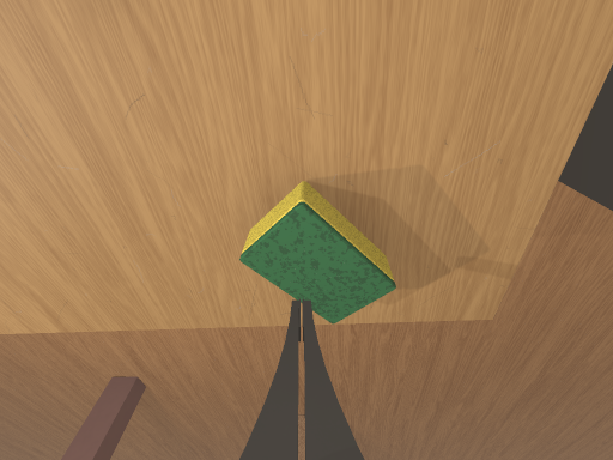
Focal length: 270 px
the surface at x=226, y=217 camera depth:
0.21 metres
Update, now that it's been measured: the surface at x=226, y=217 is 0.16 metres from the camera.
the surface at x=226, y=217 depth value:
0.16 metres
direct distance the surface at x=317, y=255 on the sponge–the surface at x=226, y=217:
0.06 metres
